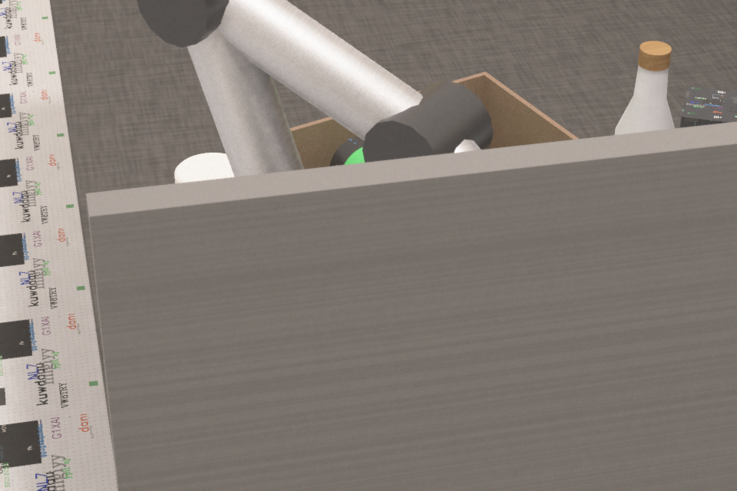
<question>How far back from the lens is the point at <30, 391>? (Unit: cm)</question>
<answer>Around 287.5 cm.</answer>
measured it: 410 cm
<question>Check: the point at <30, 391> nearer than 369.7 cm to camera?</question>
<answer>No.</answer>
